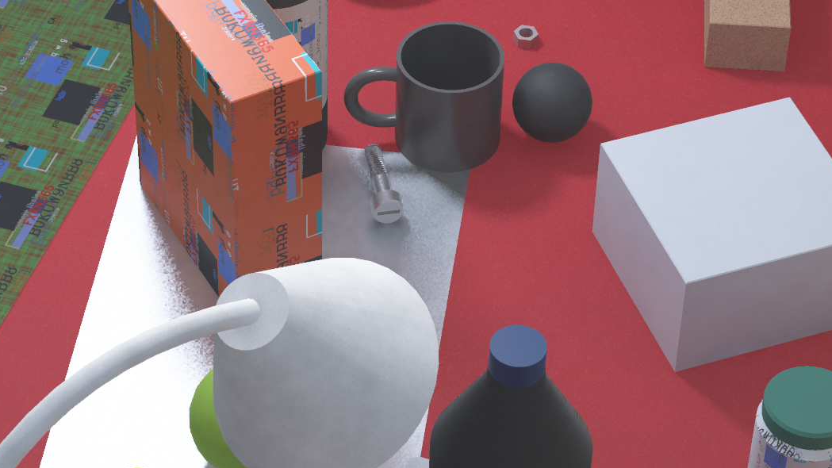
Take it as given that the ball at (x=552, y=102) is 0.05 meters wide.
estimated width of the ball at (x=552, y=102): 0.05 meters.
